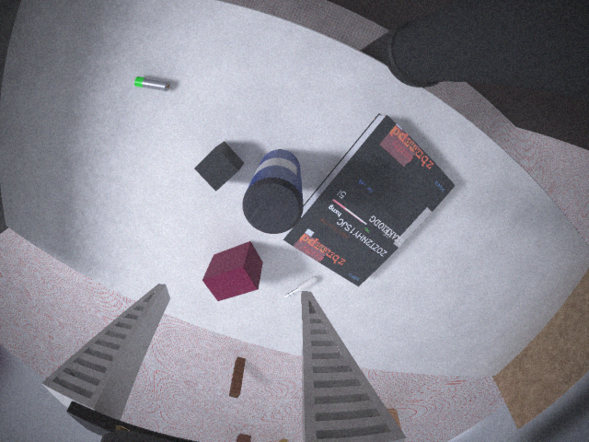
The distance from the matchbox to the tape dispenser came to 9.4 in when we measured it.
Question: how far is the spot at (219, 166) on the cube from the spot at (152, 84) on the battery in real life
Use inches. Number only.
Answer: 5.8

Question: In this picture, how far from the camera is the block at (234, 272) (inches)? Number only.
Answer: 13.3

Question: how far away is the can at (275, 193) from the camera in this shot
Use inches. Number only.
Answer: 8.6

